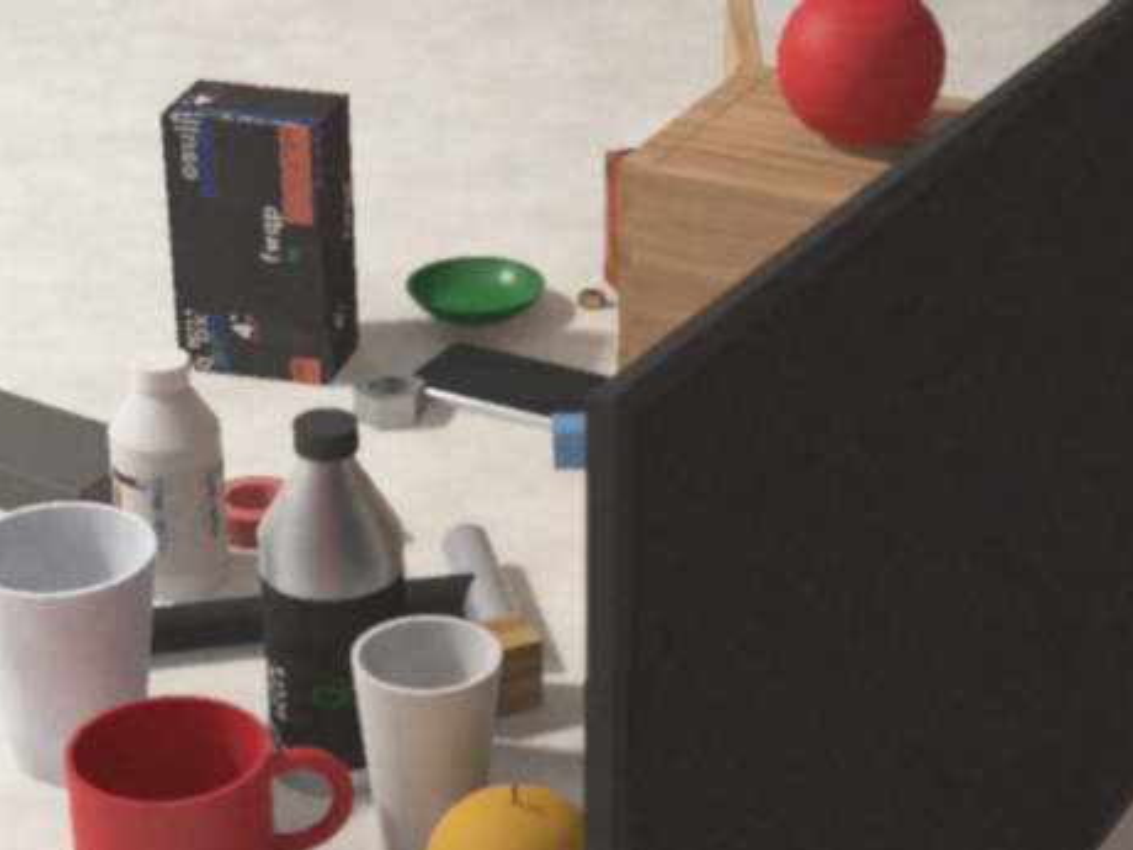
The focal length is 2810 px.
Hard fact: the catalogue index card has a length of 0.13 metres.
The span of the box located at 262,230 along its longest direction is 0.18 metres.
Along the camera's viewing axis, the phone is 1.71 metres out.
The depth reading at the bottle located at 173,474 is 1.46 metres.
